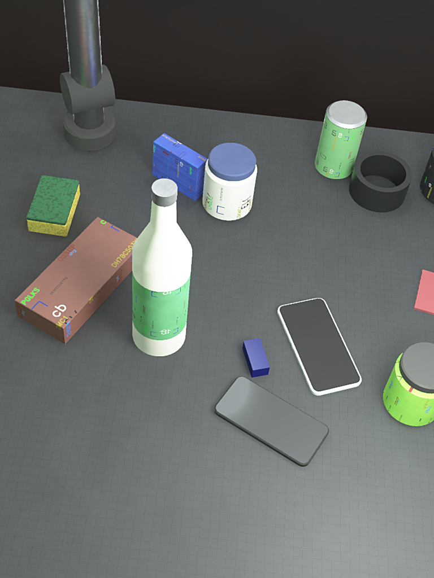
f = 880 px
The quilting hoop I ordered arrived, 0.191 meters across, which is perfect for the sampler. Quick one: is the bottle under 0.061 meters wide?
nope
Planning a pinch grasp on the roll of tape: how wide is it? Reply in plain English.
Something like 0.093 meters.
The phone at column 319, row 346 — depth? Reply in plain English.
1.261 meters from the camera.
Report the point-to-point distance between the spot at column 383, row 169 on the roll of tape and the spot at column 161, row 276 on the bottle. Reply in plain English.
Estimated: 0.553 meters.
